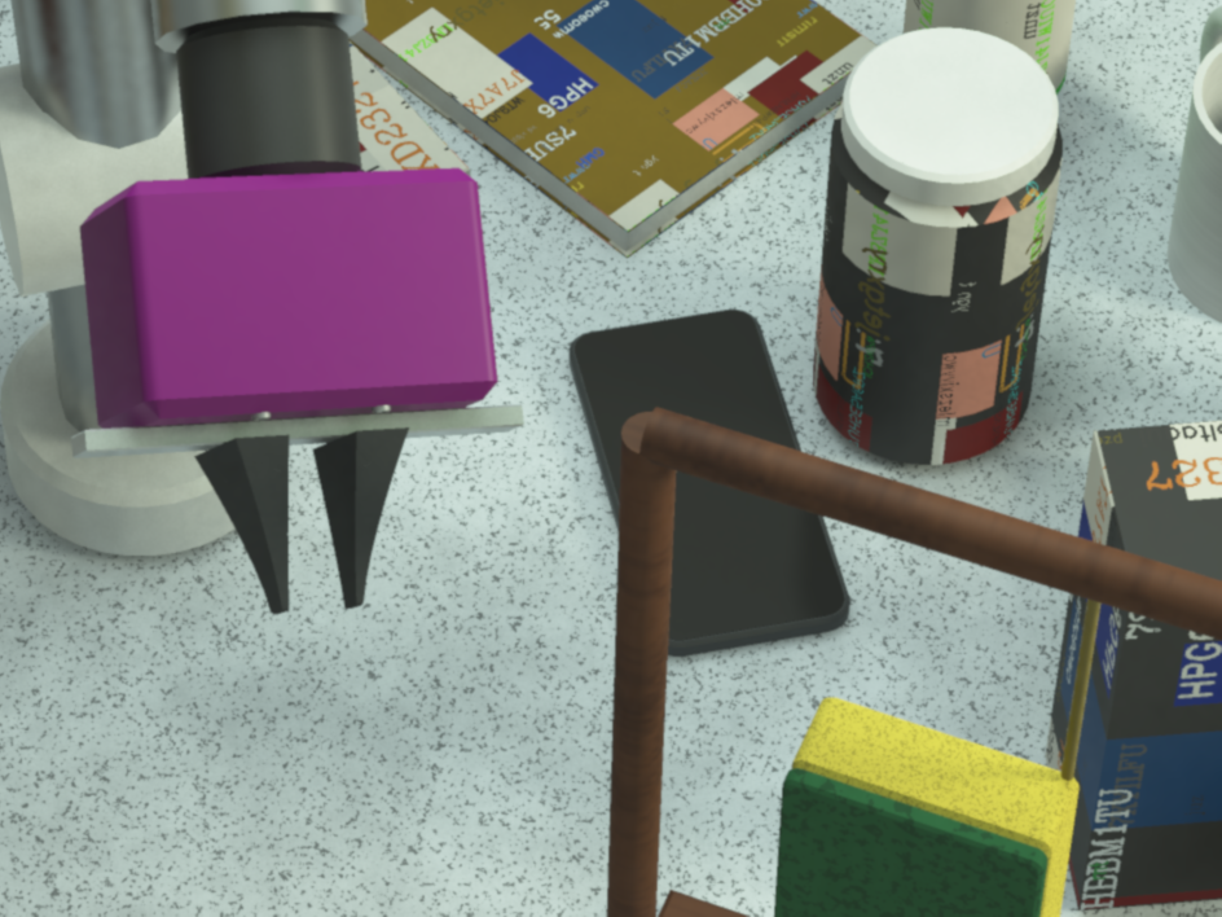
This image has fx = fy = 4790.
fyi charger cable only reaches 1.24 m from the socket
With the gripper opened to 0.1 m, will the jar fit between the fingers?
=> yes
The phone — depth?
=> 1.65 m
